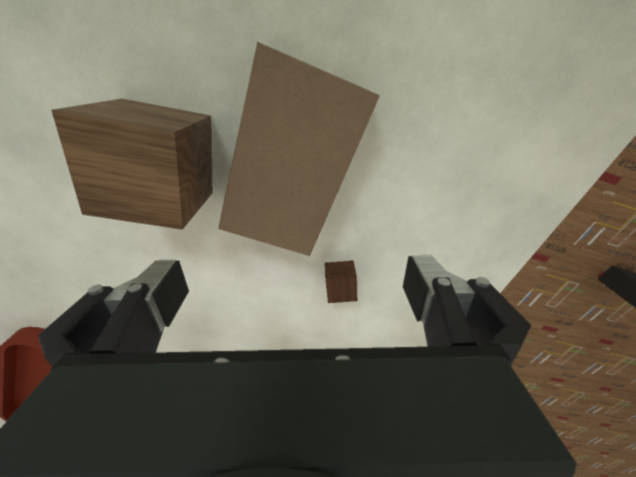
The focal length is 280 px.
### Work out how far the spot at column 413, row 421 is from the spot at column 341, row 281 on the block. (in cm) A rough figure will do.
approximately 16 cm

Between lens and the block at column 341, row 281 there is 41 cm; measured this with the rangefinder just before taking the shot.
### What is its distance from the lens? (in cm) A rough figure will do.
41 cm

